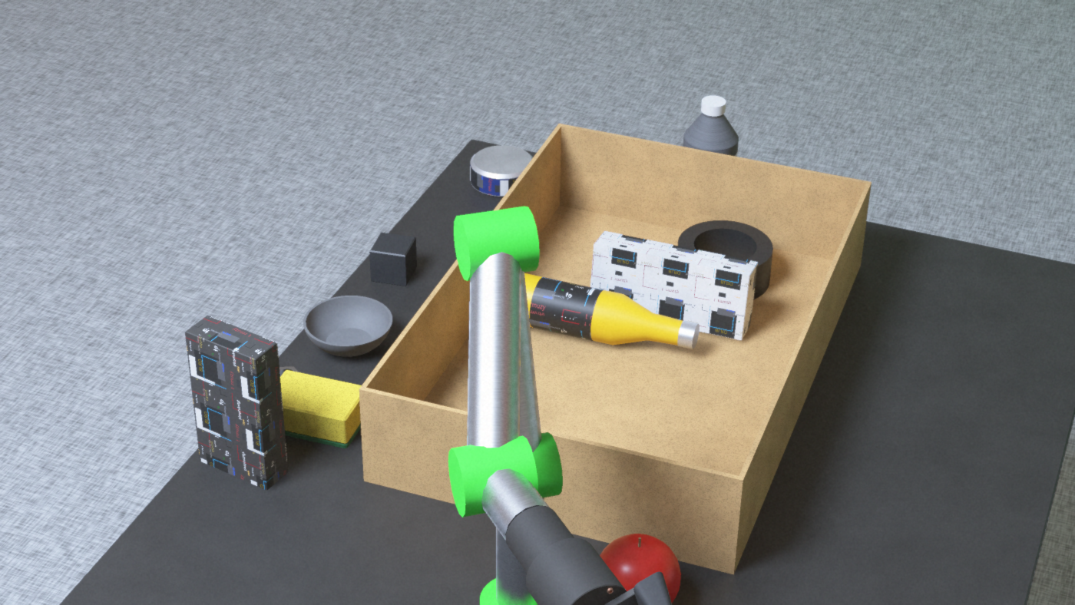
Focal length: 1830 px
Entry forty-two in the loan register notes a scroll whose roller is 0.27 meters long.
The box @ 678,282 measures 0.08 meters across.
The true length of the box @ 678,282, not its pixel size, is 0.19 meters.
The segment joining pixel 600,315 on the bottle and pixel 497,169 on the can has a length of 0.38 meters.
